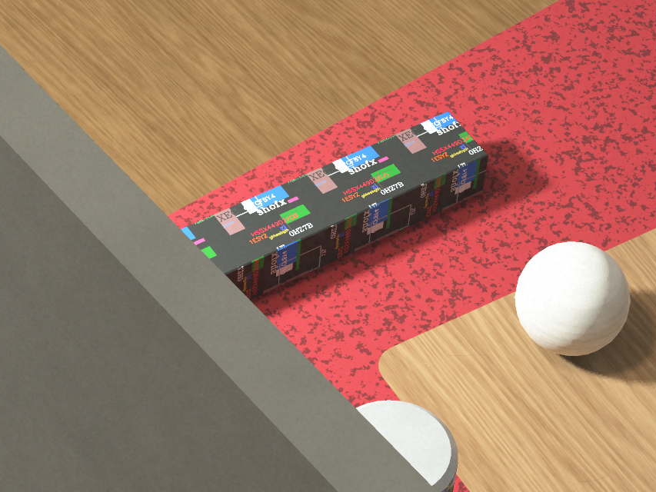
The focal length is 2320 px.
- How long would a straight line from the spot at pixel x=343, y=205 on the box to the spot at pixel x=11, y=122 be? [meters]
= 0.743
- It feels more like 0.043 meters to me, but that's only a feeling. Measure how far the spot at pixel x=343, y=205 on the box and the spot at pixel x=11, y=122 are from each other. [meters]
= 0.743
